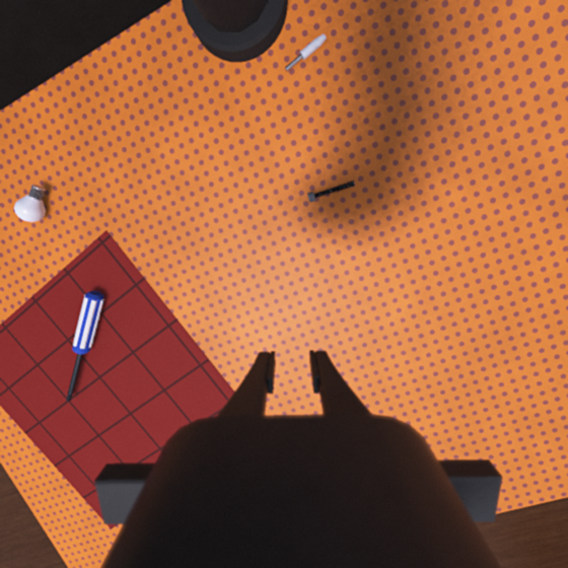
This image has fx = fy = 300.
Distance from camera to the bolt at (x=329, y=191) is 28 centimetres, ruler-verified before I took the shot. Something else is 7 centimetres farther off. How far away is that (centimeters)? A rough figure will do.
35
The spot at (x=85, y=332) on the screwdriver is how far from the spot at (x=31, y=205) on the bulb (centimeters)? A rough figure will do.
14
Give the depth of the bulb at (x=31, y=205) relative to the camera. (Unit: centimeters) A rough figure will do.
30
